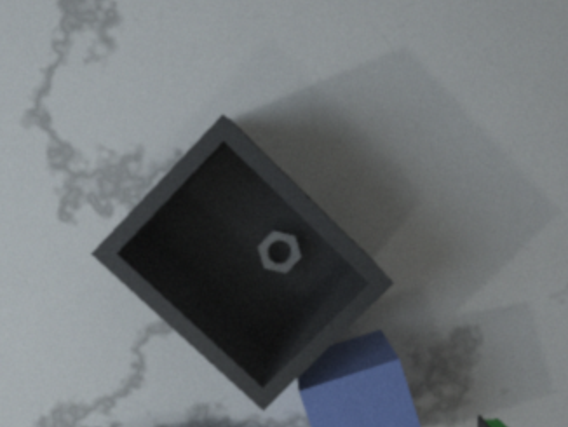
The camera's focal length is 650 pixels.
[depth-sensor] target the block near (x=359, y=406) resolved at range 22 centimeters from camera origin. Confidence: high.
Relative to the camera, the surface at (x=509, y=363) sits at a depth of 25.7 centimeters.
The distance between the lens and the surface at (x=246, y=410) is 25.6 centimeters.
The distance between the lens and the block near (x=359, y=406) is 22 centimeters.
